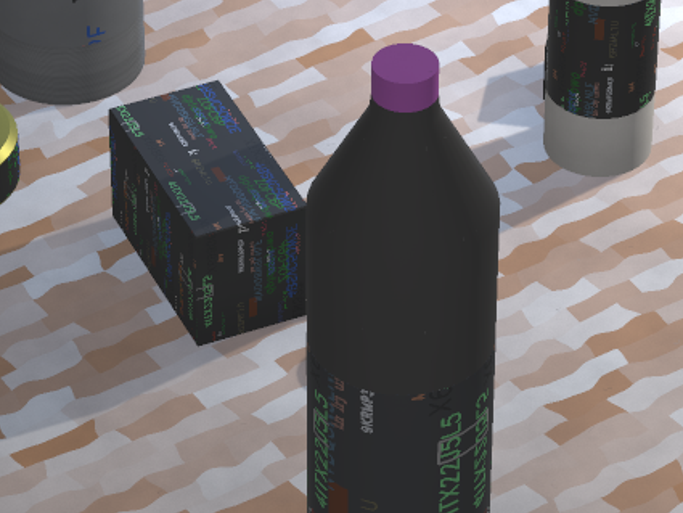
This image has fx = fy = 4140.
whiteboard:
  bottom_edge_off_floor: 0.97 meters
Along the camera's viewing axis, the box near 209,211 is 2.1 meters out.
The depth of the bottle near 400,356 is 1.9 meters.
